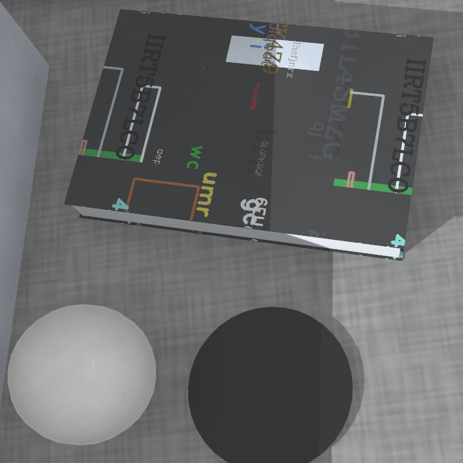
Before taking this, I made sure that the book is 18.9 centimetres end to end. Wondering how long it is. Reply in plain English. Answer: The answer is 18.9 centimetres.
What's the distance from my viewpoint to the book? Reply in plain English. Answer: The depth is 35.7 centimetres.
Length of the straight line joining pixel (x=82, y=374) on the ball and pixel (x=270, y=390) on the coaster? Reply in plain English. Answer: 9.7 centimetres
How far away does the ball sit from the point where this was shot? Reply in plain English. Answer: It's 28.1 centimetres away.
